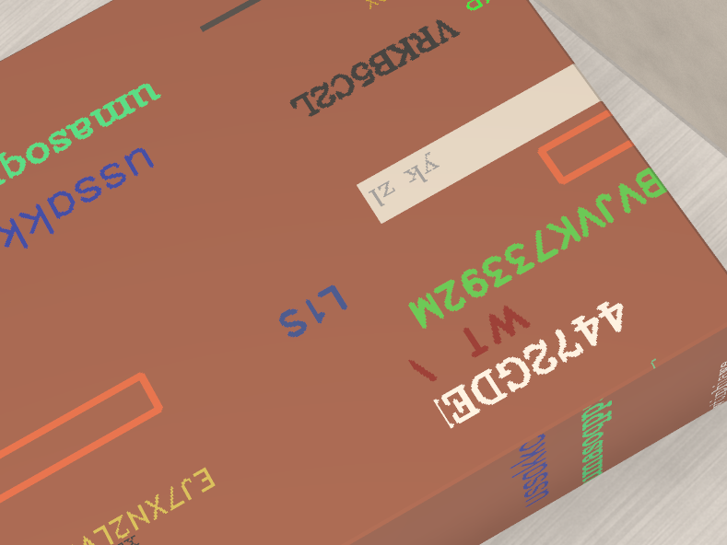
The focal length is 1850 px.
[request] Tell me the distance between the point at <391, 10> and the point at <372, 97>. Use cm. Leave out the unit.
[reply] 2.7
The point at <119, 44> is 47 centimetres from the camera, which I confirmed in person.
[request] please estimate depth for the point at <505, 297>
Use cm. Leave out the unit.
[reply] 43
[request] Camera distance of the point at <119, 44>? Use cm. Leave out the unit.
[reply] 47
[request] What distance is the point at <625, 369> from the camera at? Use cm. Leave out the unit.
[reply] 42
